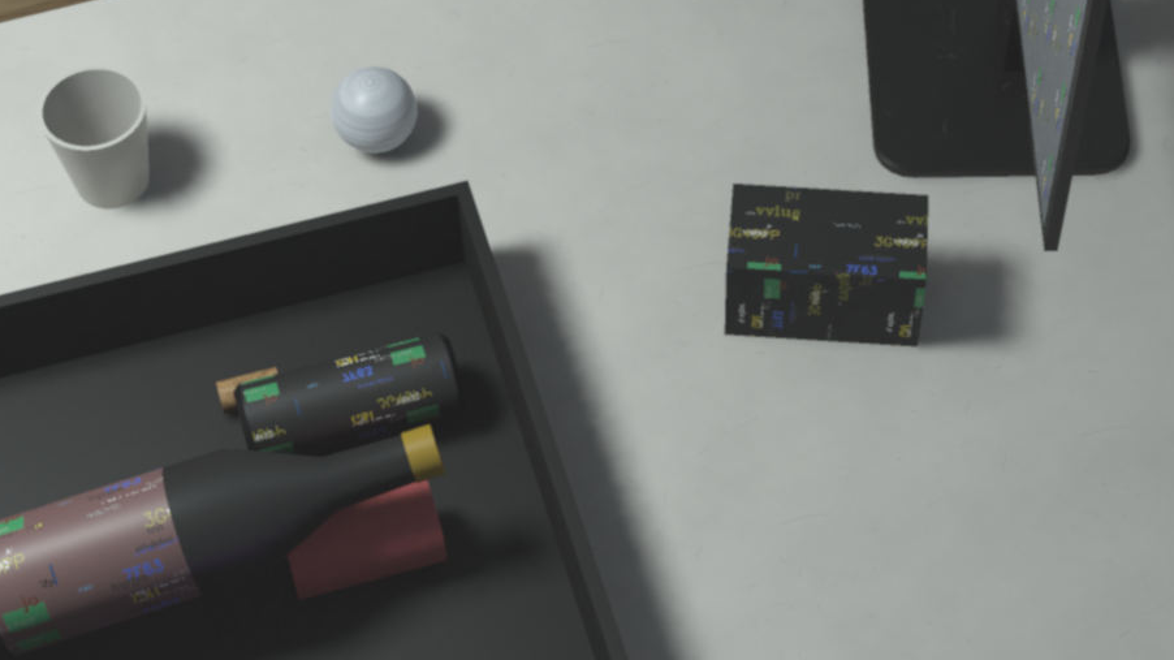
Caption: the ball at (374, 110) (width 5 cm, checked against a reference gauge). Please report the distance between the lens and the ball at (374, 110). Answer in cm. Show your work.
True span ~ 5.0 cm (your figure)
Edges: (343, 79), (404, 140)
Span in the image = sqrt((404 - 343)**2 + (140 - 79)**2) = 86 px
Focal length ~ 2690 px
Distance = focal length * true span / span in the image = 2690 * 5.0 / 86 = 156.4 cm
